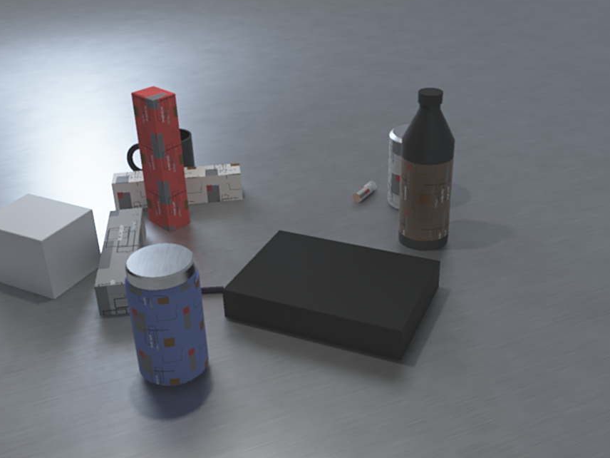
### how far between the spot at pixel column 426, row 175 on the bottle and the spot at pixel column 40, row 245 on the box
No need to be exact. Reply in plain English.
About 0.47 m, straight-line.

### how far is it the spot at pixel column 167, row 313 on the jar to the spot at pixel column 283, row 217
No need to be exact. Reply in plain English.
Just about 0.39 m.

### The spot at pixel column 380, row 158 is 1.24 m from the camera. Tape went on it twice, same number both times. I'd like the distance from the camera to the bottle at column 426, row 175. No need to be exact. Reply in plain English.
0.93 m from the camera.

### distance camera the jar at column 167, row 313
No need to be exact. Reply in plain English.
The camera is 0.71 m from the jar at column 167, row 313.

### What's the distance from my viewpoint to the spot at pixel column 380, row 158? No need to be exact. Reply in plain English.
According to the information above, 1.24 m.

